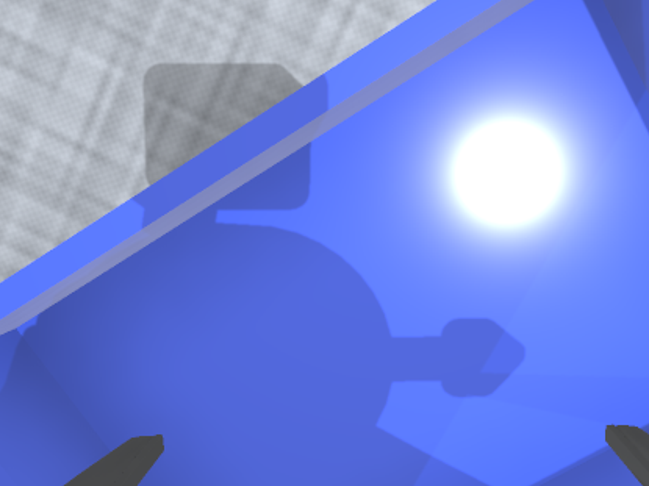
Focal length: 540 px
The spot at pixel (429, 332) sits 17.3 centimetres from the camera.
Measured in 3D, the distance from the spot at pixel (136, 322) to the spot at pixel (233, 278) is 3.6 centimetres.
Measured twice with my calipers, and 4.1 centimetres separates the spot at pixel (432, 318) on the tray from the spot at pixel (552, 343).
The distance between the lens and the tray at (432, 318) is 17.4 centimetres.
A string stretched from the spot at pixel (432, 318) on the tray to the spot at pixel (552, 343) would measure 4.1 centimetres.
